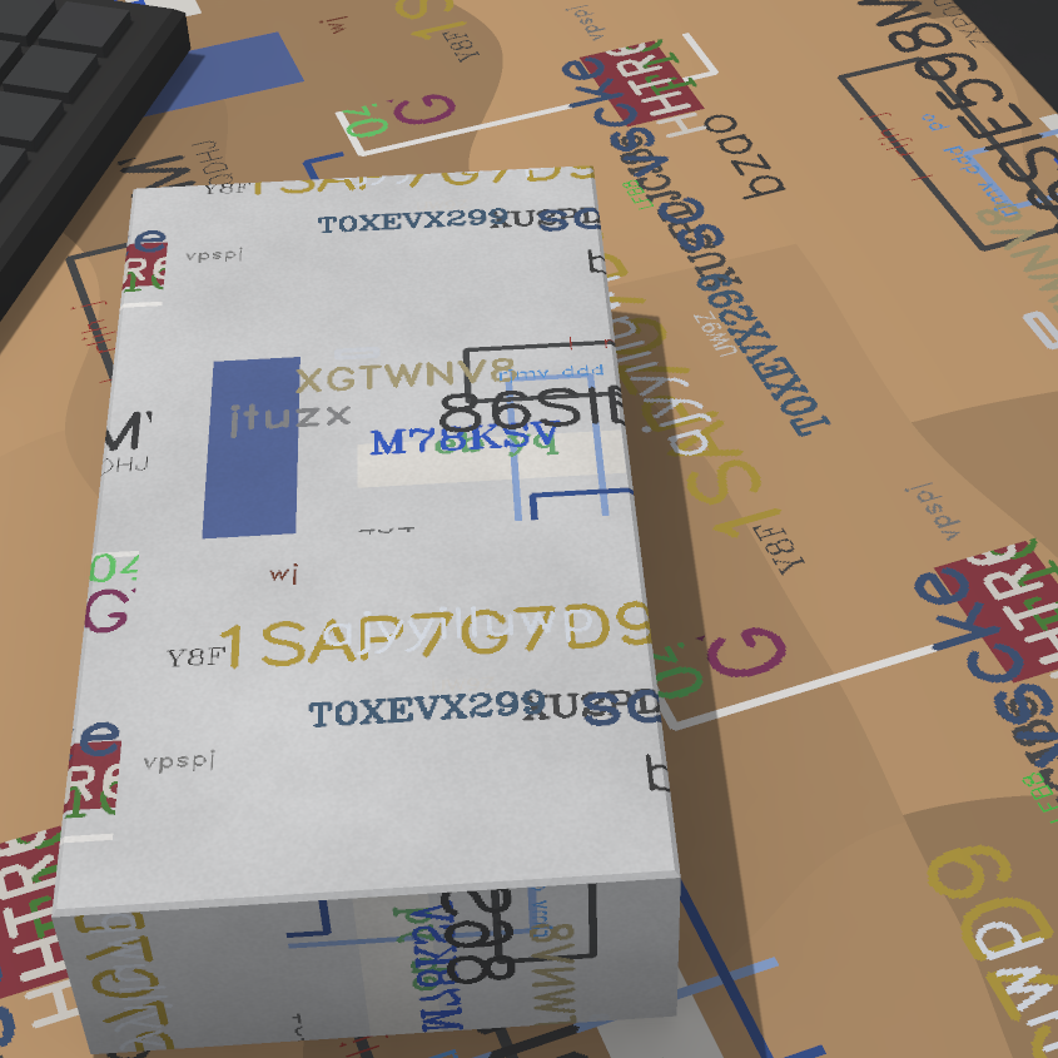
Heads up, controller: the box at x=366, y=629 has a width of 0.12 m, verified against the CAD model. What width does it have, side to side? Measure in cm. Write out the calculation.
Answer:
Actual size ≈ 12.0 cm (given)
So the width is 12.0 cm.
